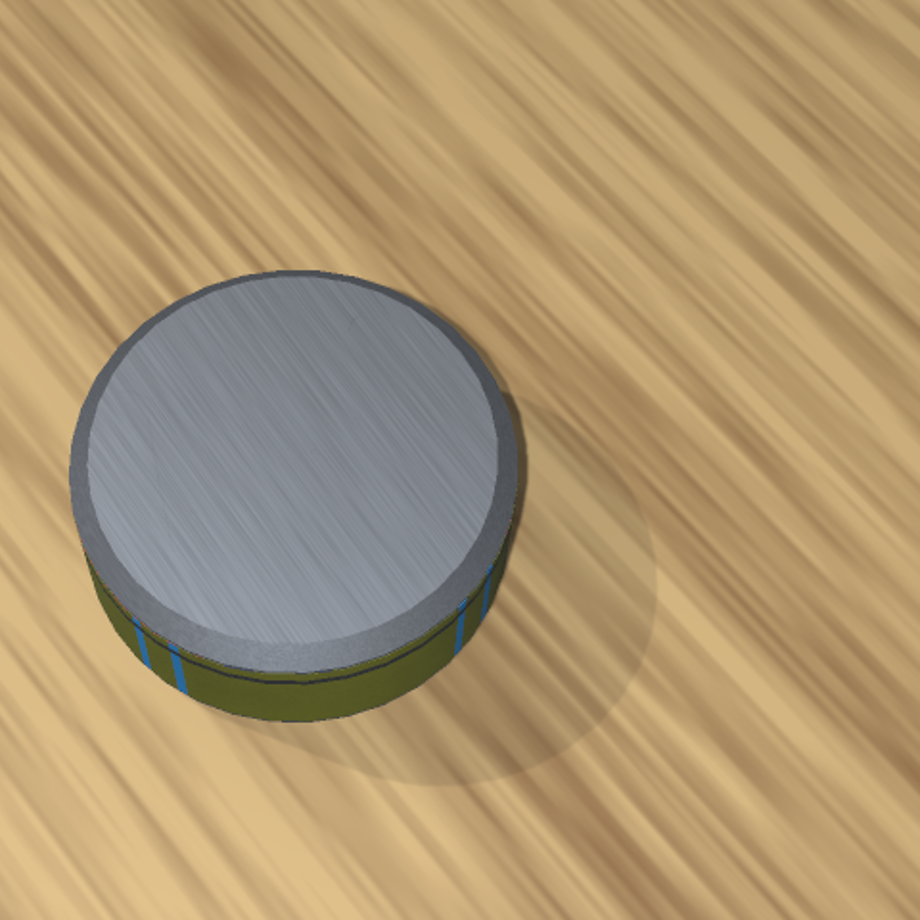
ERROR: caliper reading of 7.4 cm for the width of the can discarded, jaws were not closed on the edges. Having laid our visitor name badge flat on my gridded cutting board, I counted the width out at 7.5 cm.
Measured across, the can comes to 8.3 cm.
